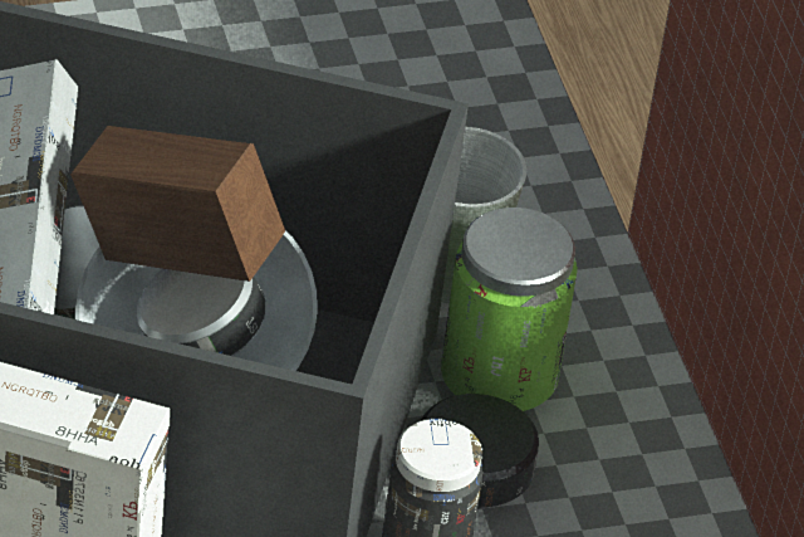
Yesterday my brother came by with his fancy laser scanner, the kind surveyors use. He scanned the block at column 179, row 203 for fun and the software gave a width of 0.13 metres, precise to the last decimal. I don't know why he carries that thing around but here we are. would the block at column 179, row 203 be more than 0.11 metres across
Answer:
Yes
